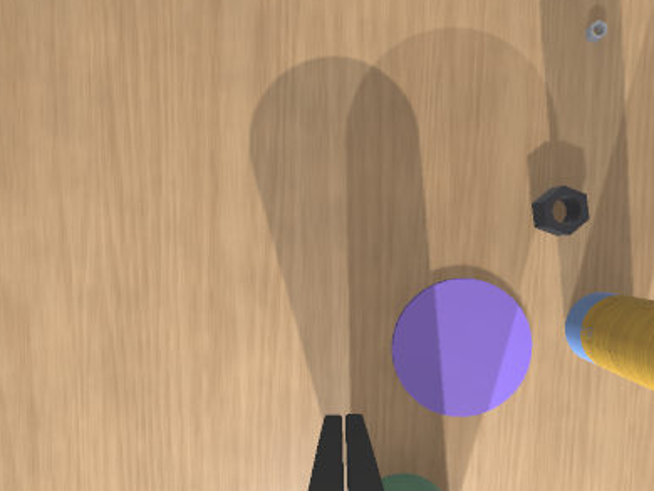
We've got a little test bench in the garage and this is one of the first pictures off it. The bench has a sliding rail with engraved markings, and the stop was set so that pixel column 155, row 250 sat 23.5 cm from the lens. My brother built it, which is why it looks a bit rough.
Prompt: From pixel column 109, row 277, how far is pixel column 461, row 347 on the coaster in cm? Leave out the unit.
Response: 22

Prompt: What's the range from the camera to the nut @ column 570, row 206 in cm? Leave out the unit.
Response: 22.8

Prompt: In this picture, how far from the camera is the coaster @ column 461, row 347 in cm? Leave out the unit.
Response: 23

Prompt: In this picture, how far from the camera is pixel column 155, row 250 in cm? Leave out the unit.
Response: 23.5

